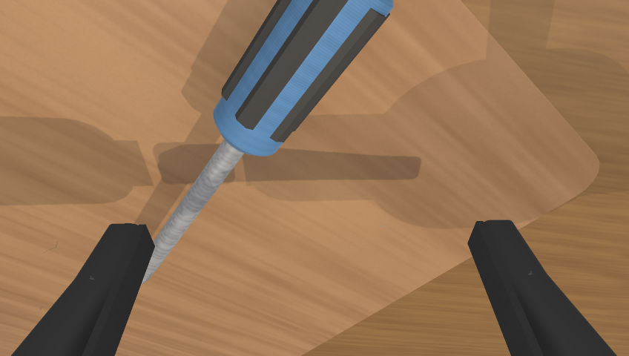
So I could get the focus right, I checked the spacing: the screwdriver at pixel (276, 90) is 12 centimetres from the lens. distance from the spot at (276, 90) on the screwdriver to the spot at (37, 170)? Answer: Roughly 12.7 centimetres.
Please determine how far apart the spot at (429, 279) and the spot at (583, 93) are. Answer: Roughly 13.1 centimetres.
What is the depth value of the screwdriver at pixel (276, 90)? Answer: 12 centimetres.
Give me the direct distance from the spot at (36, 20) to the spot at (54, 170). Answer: Roughly 7 centimetres.
